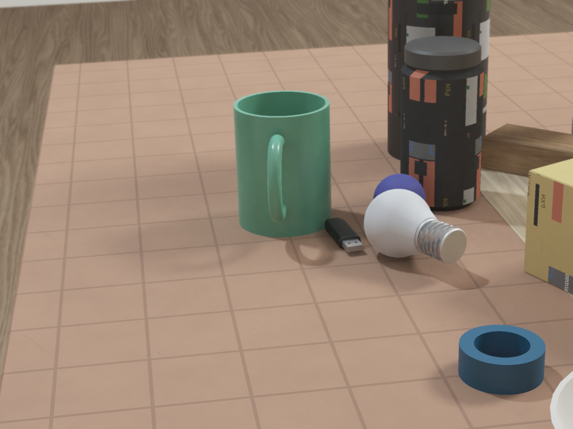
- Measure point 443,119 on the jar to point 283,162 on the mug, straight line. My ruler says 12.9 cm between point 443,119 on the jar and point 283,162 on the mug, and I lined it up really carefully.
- I get 12.9 cm.
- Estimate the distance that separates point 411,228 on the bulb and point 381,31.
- It comes to 371.4 cm.
